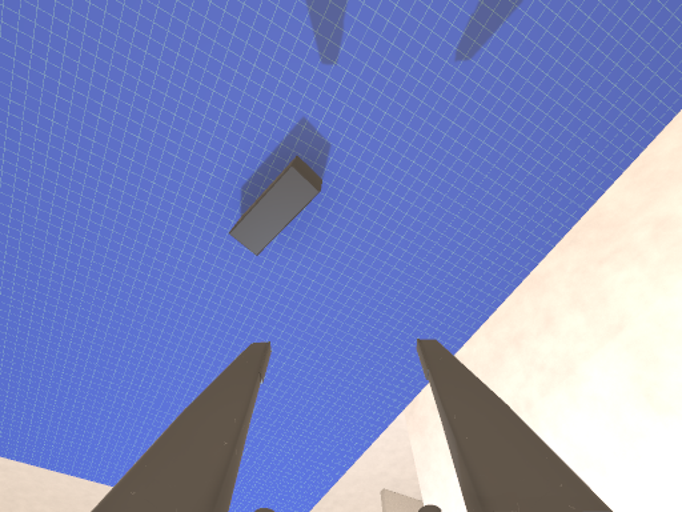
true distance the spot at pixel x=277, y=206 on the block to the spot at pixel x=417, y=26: 14.8 centimetres
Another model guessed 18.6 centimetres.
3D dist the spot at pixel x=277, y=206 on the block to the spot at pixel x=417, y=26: 14.8 centimetres
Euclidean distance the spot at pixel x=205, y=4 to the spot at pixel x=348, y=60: 9.5 centimetres
